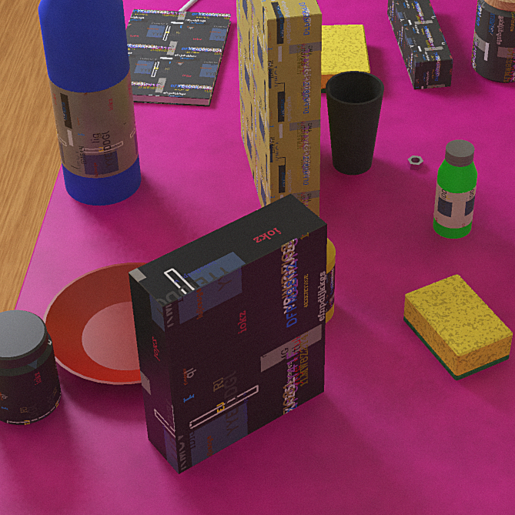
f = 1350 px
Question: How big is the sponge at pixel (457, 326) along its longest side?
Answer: Estimated 0.1 m.

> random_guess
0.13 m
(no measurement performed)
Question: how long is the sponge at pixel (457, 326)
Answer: Somewhere around 0.1 m.

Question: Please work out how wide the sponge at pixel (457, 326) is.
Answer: Just about 0.07 m.

